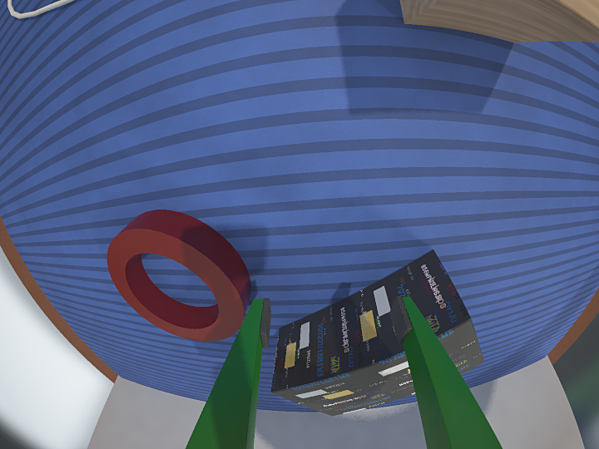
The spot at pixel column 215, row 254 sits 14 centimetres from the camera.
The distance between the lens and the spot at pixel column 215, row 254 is 14 centimetres.
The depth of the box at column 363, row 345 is 13.4 centimetres.
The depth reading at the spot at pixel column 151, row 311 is 17 centimetres.
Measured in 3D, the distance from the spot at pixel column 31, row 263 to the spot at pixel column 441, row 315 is 48.5 centimetres.
